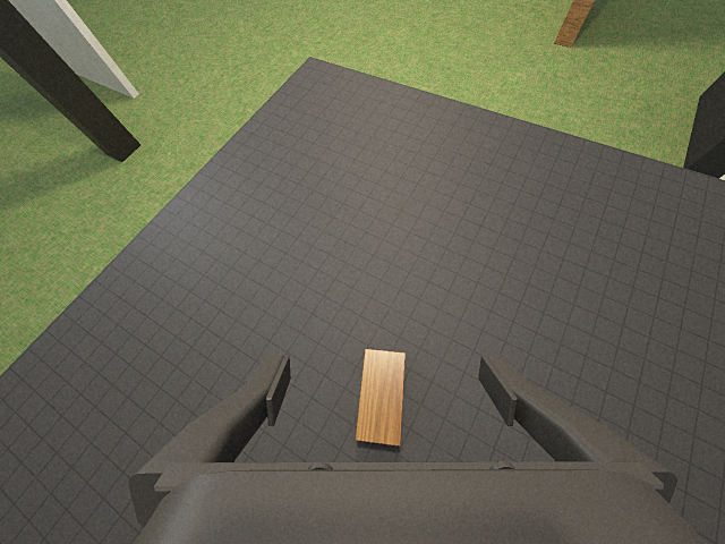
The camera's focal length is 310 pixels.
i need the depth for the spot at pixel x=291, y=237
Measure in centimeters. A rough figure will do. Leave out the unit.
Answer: 51
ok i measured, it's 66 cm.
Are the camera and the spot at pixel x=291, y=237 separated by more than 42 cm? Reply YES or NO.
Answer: YES
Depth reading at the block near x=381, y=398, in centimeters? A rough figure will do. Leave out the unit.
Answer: 48
